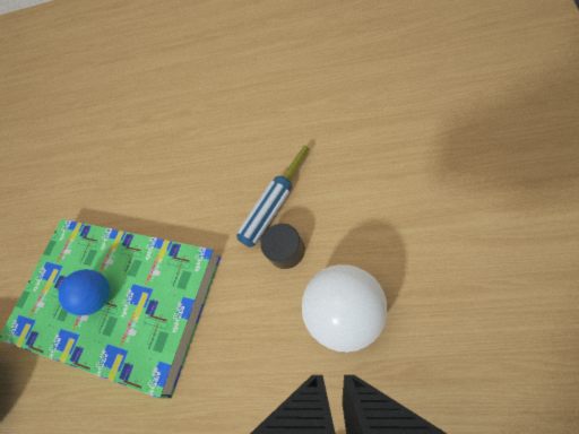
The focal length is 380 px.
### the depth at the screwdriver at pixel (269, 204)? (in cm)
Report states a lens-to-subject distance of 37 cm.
37 cm

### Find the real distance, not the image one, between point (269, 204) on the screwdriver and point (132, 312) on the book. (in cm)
About 16.4 cm

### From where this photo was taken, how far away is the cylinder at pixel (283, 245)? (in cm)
About 34.3 cm

